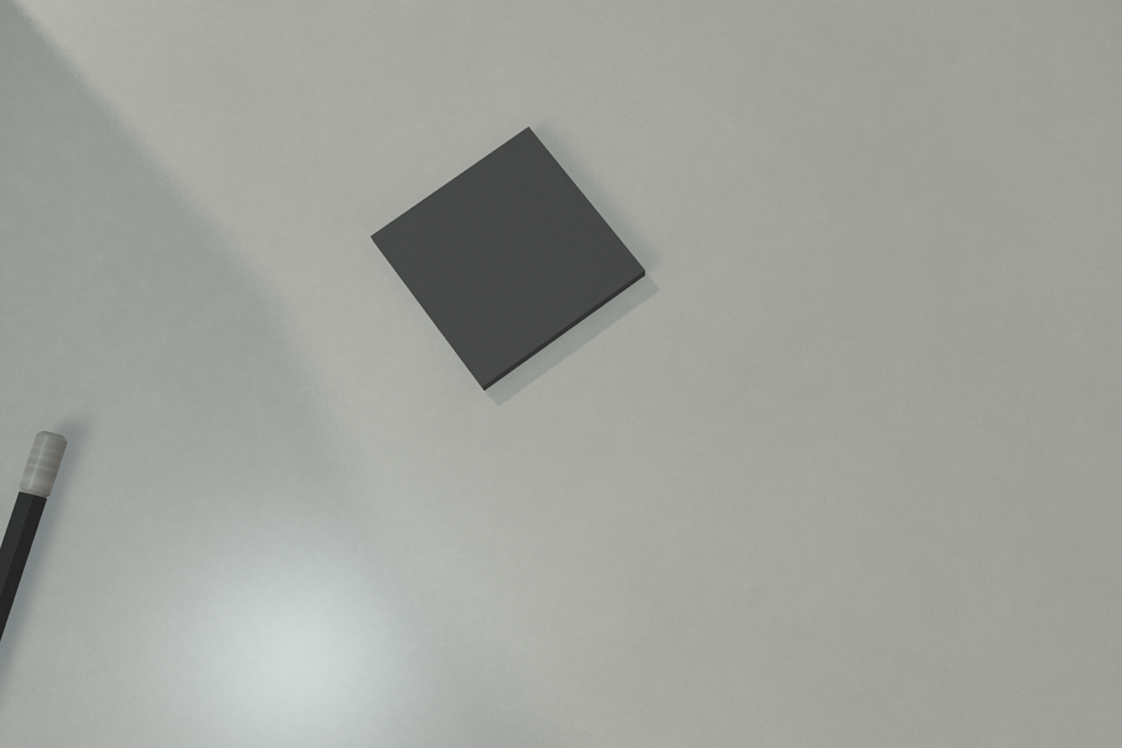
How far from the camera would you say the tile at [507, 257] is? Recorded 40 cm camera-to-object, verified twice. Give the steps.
Depth ≈ 40.0 cm (given)
So the depth is 40.0 cm.
